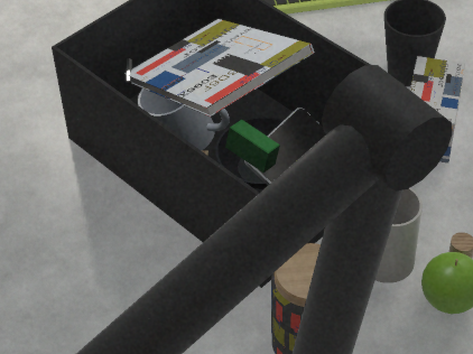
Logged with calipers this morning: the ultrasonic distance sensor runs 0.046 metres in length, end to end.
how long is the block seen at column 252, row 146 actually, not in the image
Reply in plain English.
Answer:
Along its longest axis, the block seen at column 252, row 146 measures 0.07 metres.
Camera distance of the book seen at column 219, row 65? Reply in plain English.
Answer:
Seen from the camera, the book seen at column 219, row 65 lies at a depth of 1.4 metres.
